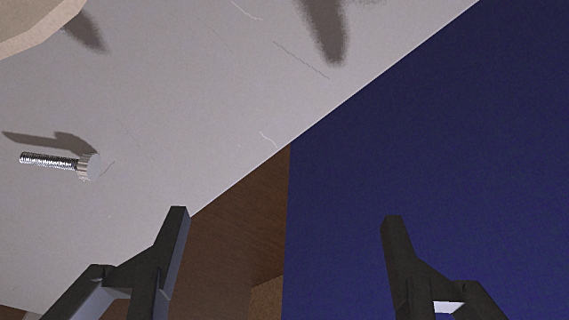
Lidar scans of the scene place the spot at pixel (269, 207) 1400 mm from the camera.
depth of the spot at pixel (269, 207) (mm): 1400
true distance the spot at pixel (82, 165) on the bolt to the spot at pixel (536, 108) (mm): 522
